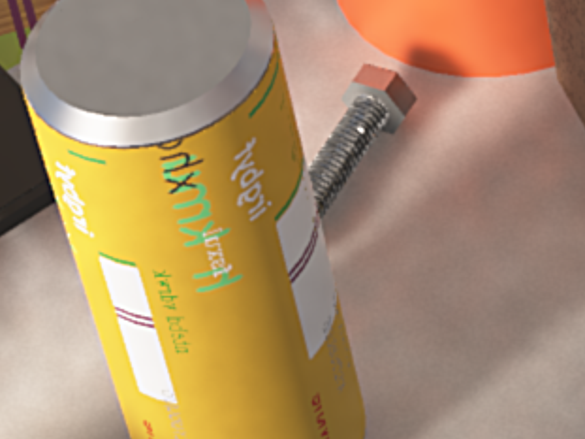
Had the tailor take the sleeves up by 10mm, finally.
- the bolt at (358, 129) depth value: 920mm.
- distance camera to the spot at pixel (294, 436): 836mm.
